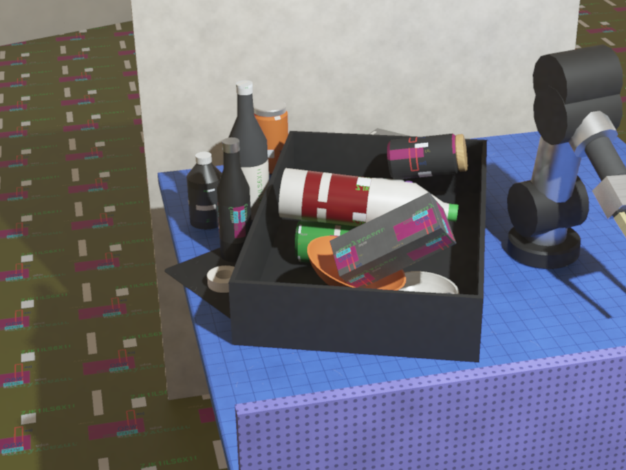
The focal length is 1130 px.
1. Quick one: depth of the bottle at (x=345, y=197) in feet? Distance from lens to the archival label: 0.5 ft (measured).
6.4 ft.
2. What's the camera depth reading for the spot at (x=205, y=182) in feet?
7 ft.
